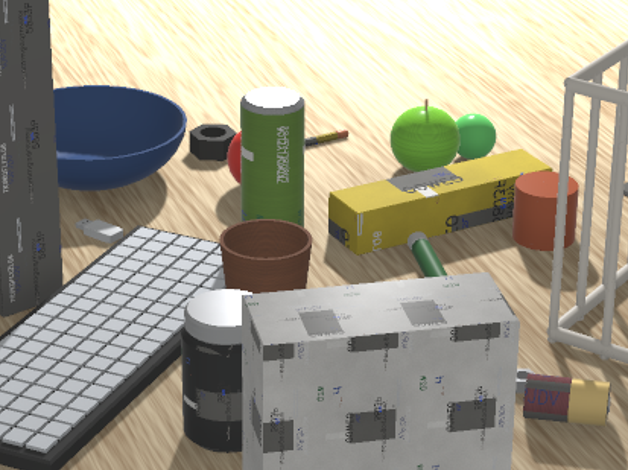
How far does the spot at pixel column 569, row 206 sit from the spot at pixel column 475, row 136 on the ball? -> 0.6 ft
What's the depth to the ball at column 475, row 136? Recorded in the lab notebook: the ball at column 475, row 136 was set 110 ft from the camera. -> I think there's been a mix-up: it looks like 6.4 ft, not 110 ft.
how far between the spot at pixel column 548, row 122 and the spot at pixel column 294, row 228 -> 1.7 ft
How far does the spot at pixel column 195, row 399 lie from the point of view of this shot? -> 4.9 ft
